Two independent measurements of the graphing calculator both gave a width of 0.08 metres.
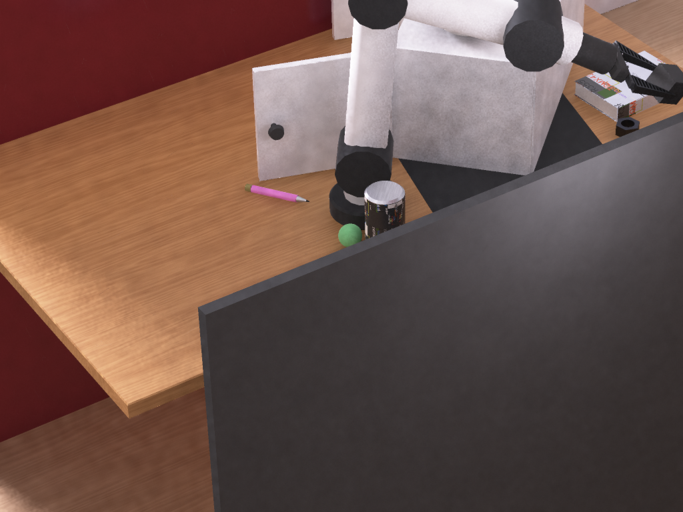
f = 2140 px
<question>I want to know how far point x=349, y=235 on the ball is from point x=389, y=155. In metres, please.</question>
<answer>0.15 metres.</answer>
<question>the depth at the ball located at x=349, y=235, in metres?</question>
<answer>3.53 metres.</answer>
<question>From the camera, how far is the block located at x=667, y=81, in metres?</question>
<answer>3.43 metres.</answer>
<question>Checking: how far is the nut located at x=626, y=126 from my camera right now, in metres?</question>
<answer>3.82 metres.</answer>
